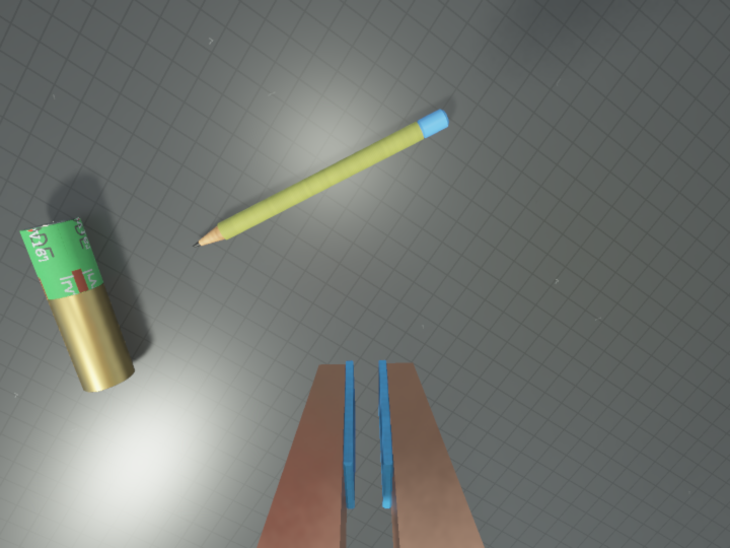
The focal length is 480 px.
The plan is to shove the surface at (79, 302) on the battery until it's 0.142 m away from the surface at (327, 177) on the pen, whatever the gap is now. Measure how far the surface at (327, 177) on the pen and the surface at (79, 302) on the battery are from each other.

0.11 m

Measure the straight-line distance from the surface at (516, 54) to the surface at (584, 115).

0.039 m

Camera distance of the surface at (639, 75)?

0.199 m

